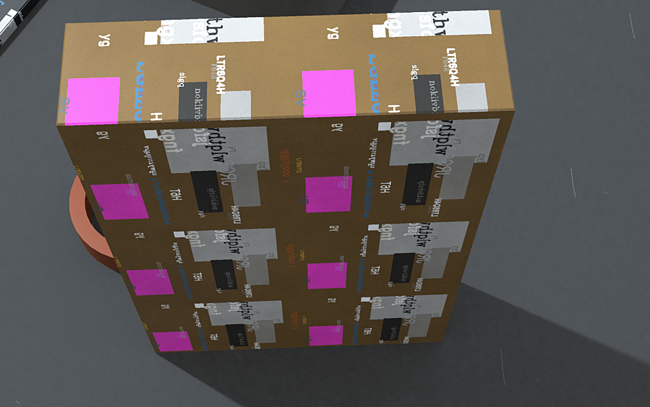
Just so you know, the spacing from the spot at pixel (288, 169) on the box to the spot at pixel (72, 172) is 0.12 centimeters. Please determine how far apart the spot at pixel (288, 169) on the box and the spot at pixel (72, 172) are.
Roughly 33.5 centimeters. The 0.12 centimeters figure must have the wrong number or unit.
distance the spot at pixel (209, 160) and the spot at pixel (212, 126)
about 2.9 centimeters
